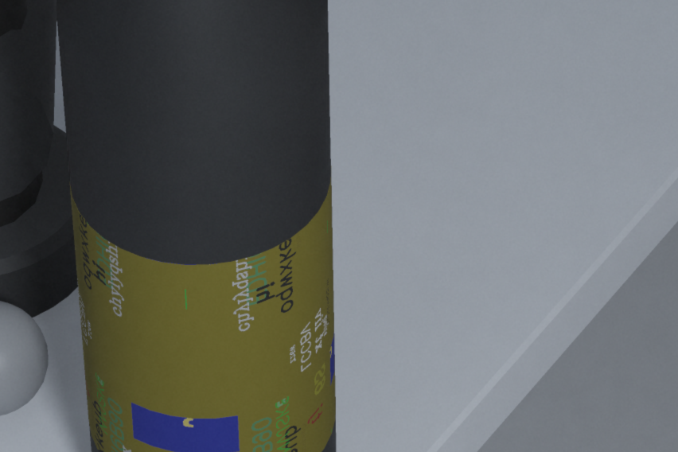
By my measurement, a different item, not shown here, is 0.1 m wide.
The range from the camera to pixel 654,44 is 1.6 m.
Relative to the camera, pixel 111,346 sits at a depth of 1.4 m.
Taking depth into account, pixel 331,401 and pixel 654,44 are 0.3 m apart.
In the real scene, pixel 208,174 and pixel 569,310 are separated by 0.3 m, point to point.
